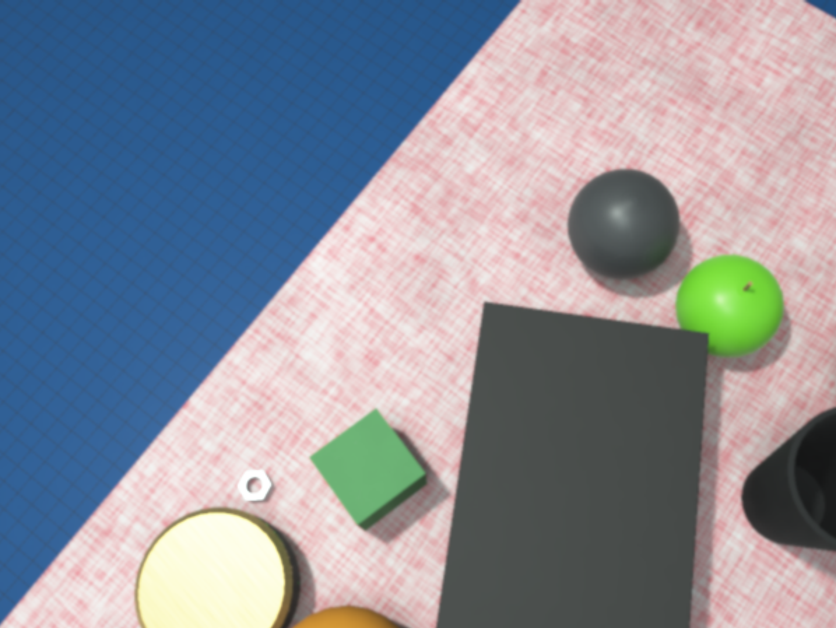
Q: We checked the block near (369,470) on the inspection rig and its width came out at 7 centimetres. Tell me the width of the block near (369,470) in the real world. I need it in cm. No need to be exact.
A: 7 centimetres
